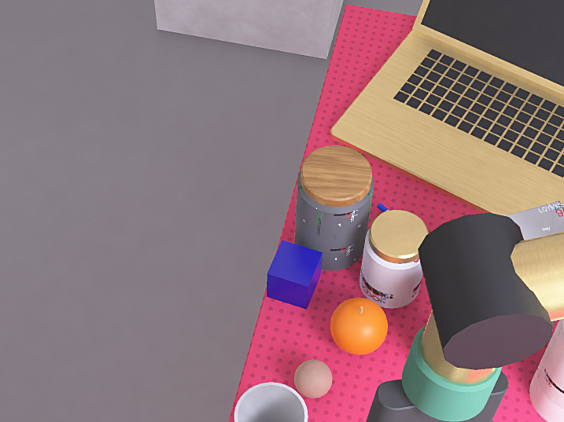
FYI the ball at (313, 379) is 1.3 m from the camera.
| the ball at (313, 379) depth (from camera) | 1.3 m. |
